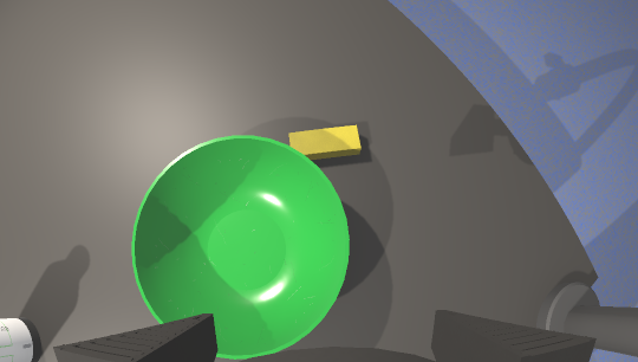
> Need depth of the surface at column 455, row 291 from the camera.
Around 285 millimetres.
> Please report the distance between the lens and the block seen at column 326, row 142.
About 310 millimetres from the camera.
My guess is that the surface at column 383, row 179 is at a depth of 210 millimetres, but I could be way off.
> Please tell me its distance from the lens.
317 millimetres.
